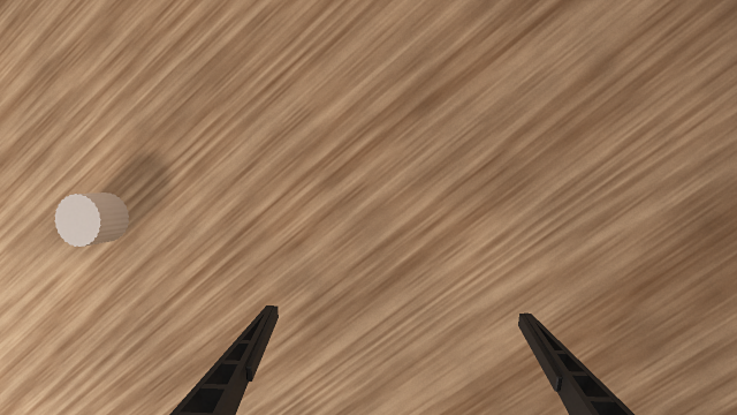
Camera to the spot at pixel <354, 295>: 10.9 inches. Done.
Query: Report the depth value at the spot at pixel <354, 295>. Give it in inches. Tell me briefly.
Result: The spot at pixel <354, 295> has a depth from the camera of 10.9 inches.
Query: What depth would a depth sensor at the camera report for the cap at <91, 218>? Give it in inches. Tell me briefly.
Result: The camera sees the cap at <91, 218> at a depth of 11 inches.
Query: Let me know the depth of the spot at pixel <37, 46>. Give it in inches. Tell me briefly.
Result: The spot at pixel <37, 46> is at a depth of 12.1 inches.
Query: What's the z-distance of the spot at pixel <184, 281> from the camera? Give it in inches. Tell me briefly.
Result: The camera sees the spot at pixel <184, 281> at a depth of 11.7 inches.
